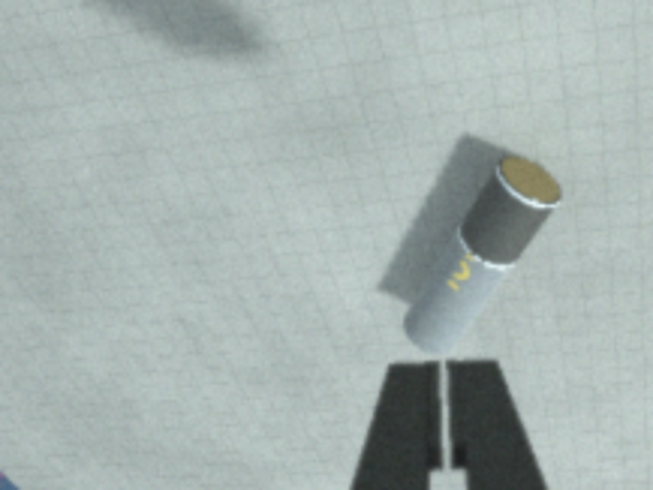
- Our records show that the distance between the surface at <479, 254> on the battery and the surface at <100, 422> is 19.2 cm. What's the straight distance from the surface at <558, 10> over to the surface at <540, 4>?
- ~0.4 cm
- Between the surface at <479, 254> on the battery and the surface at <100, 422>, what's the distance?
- 19.2 cm
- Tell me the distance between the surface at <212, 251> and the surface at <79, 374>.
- ~9.4 cm
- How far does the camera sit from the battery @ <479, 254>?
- ~15.4 cm
